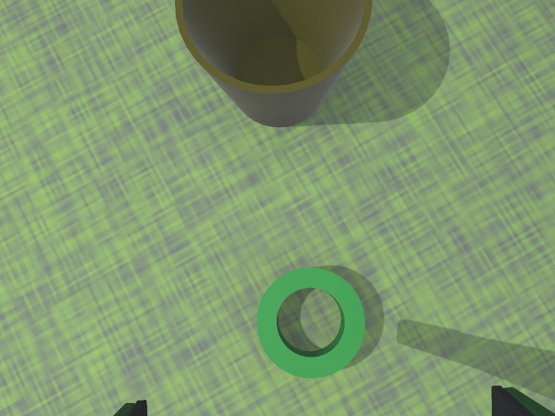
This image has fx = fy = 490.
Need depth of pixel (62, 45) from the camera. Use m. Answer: around 0.27 metres
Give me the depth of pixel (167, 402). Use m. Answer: around 0.25 metres
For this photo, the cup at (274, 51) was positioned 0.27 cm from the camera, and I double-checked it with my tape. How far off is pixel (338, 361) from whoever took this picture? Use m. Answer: around 0.23 metres
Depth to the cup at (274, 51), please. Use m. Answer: About 0.27 metres, going by the photo. Is 0.27 cm a typo?
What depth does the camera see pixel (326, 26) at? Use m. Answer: around 0.24 metres
